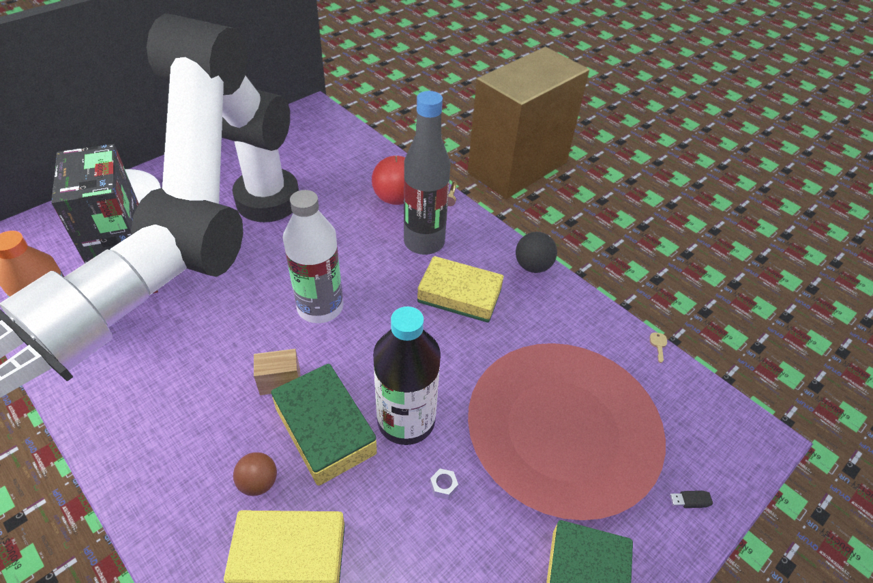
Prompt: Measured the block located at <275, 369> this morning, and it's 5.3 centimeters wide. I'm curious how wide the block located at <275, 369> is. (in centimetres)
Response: It's 5.3cm.

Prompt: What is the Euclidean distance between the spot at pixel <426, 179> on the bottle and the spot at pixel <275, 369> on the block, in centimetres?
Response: Straight line: 31cm.

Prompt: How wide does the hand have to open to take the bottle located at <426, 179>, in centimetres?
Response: 6.1cm

